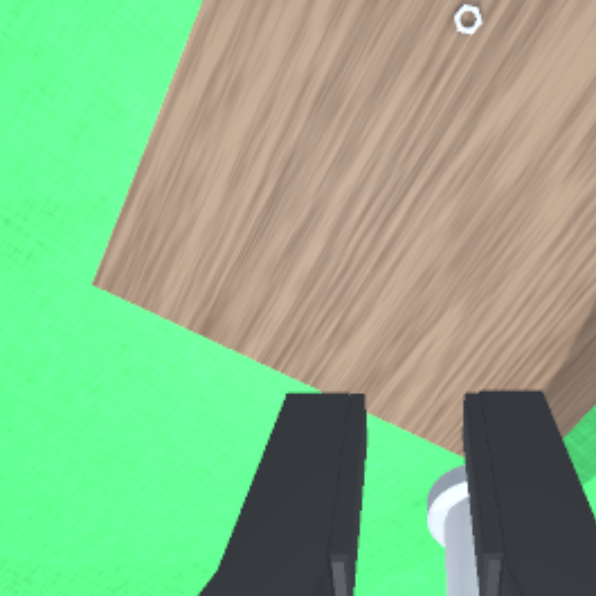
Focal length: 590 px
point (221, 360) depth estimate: 43.8 cm
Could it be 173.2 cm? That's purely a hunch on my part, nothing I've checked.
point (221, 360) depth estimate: 43.8 cm
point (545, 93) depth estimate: 30.7 cm
